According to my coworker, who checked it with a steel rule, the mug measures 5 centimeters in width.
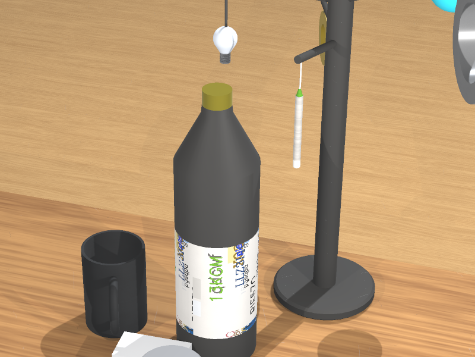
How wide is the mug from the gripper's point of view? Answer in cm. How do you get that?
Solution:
Real size ~ 5.0 cm, as given
Answer: 5.0 cm
